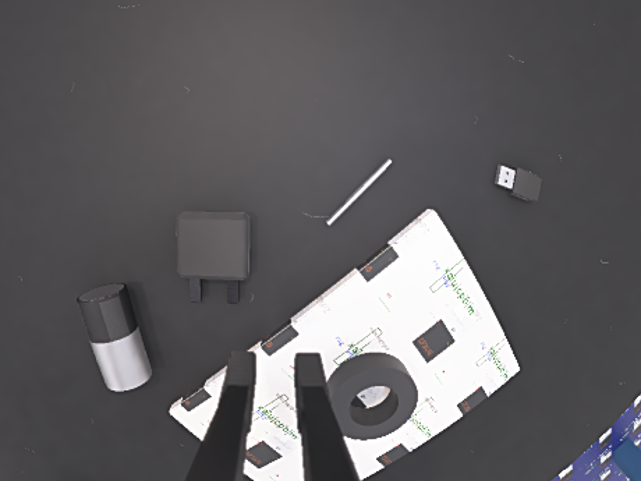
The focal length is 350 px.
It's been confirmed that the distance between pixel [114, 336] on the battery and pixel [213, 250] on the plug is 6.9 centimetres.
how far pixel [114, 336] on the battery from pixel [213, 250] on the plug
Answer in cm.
Straight line: 6.9 centimetres.

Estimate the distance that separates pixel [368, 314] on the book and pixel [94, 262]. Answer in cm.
It comes to 15.6 centimetres.

